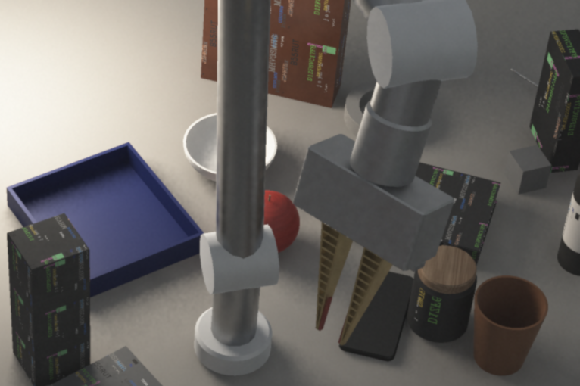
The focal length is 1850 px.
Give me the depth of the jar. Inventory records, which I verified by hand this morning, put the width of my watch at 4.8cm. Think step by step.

True size ≈ 7.4 cm
Edges: (412, 288), (472, 300)
Size in pixels = √((472 - 412)² + (300 - 288)²) = 61 px
Depth = focal length × true size / size in pixels = 1850 × 7.4 / 61 = 224.4 cm
